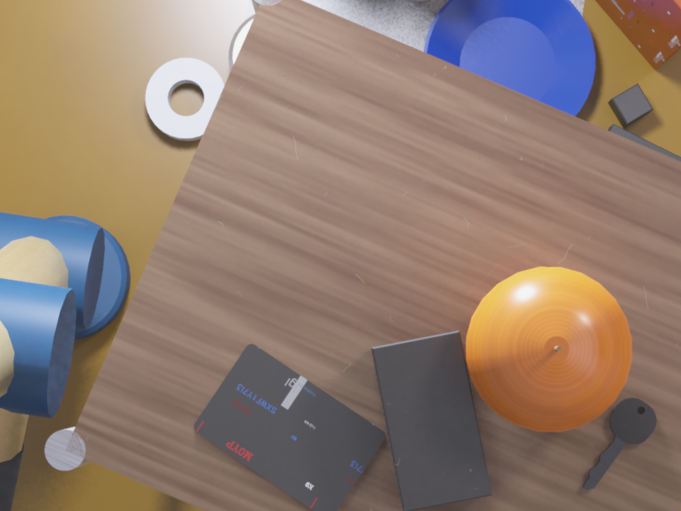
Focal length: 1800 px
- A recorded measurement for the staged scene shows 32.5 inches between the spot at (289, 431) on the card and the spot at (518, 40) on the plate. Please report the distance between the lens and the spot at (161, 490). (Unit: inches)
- 41.7 inches
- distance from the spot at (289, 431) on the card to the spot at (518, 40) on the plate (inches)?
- 32.5 inches
